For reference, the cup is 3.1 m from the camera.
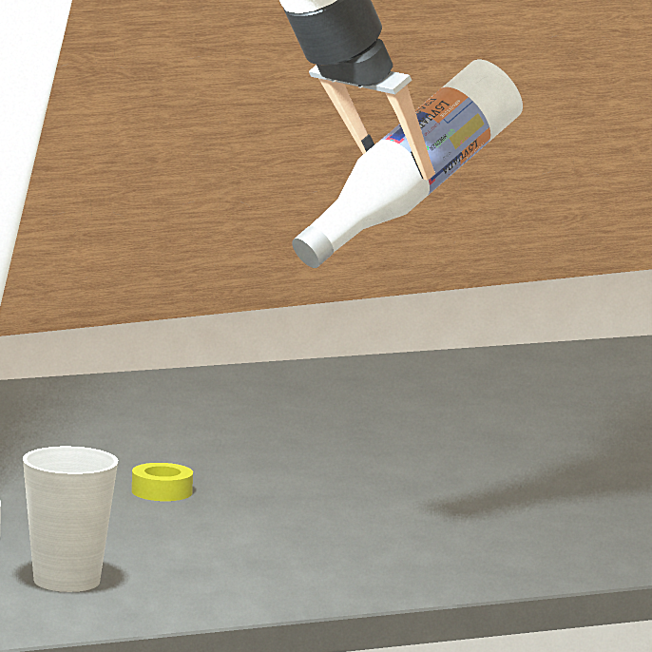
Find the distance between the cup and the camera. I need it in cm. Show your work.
Depth ≈ 310.0 cm (your figure)
No estimate is needed, so the answer is 310.0 cm.
